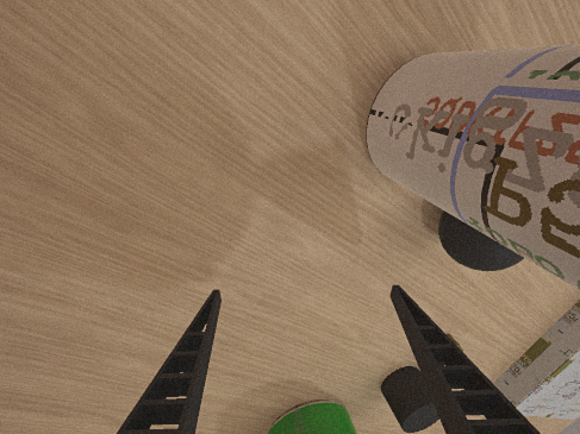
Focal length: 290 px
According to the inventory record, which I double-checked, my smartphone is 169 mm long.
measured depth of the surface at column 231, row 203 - 127 mm
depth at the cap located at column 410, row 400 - 202 mm
